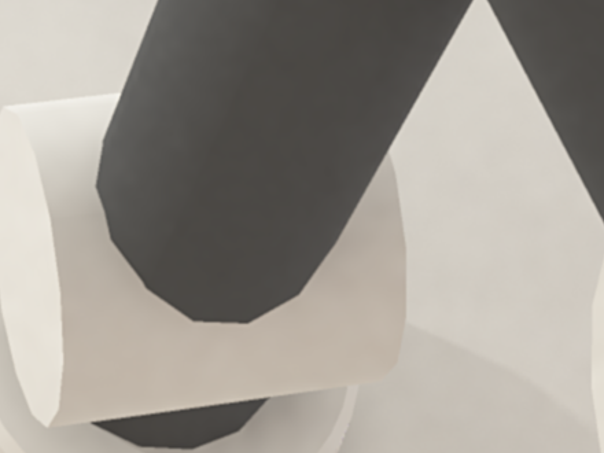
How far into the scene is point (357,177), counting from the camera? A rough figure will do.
It's about 118 centimetres away.
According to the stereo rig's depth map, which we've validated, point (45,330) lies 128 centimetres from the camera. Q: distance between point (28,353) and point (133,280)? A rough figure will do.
It comes to 7 centimetres.
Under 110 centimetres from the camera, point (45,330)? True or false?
False
